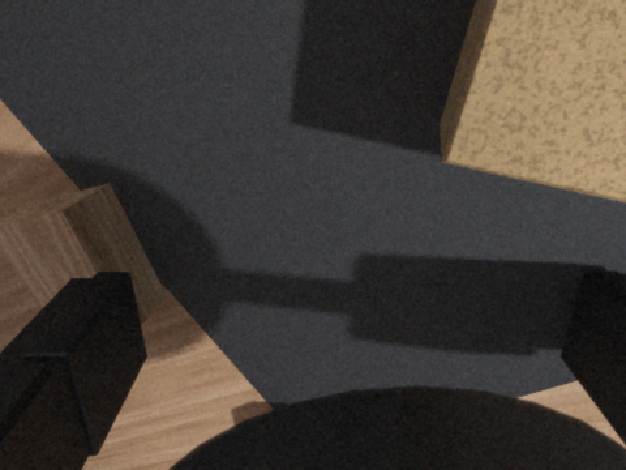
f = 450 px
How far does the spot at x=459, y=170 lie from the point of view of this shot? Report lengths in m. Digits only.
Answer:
0.108
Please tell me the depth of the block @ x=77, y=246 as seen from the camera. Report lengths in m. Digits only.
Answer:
0.121
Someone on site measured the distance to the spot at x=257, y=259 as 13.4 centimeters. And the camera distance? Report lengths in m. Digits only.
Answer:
0.134
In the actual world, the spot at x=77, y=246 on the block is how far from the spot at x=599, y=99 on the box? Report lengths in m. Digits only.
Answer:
0.121
